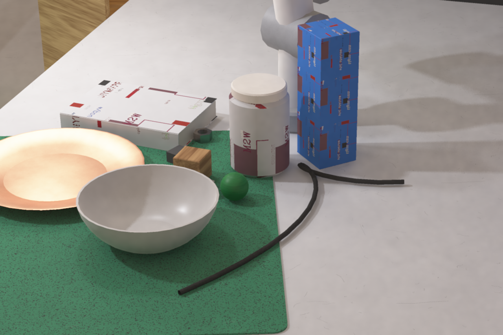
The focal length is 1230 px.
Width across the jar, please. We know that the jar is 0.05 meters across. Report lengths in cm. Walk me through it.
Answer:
True size ≈ 5.0 cm (your figure)
Answer: 5.0 cm
